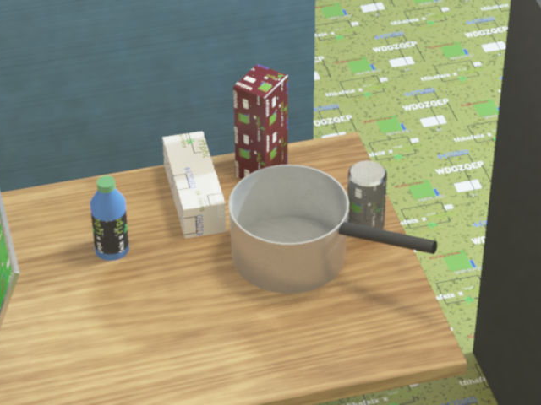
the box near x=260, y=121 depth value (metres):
2.88
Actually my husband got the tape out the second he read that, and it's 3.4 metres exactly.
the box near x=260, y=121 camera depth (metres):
3.4
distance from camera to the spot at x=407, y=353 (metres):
3.16
